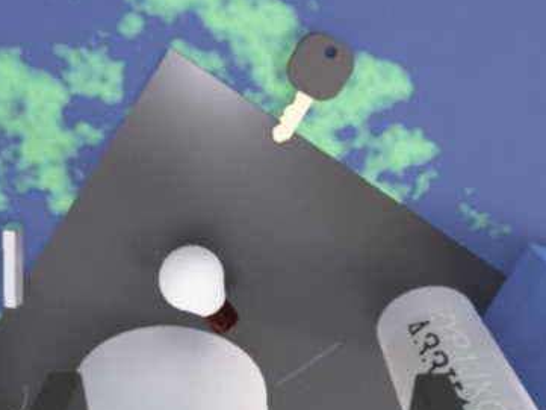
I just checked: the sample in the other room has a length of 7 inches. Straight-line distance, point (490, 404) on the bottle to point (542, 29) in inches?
4.8 inches
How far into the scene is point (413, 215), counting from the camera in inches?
7.7 inches
